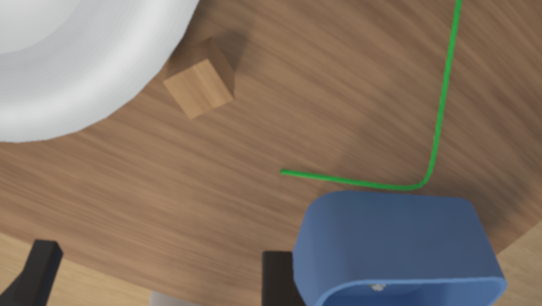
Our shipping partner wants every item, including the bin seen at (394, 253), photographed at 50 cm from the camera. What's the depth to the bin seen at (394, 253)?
Around 27 cm

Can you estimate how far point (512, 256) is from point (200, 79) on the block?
Around 190 cm

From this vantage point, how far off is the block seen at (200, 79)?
Around 21 cm

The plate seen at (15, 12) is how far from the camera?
Around 20 cm

